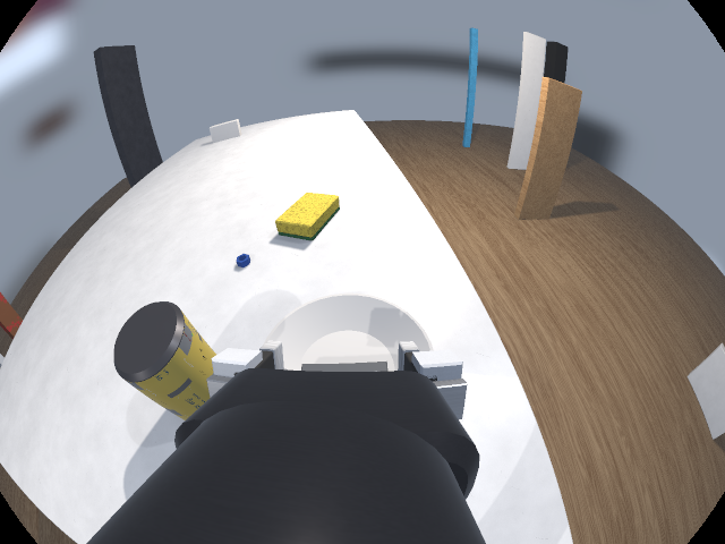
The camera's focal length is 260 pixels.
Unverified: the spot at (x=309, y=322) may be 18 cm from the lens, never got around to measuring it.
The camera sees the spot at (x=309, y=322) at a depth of 27 cm.
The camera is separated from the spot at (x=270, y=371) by 8 cm.
